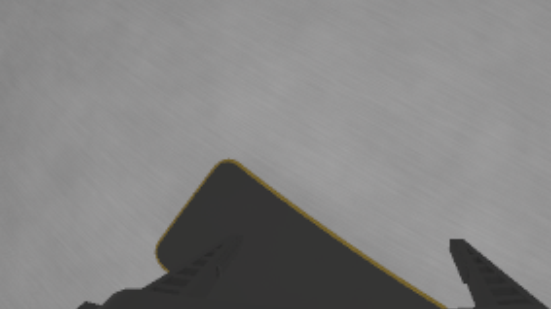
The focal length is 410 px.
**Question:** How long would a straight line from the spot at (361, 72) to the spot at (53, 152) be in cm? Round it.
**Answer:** 21 cm

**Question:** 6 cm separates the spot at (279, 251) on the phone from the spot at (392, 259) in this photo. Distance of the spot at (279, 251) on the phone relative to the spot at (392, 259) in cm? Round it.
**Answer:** 6 cm

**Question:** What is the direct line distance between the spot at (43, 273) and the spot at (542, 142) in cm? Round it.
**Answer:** 33 cm

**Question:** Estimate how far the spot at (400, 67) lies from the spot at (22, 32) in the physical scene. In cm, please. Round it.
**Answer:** 31 cm

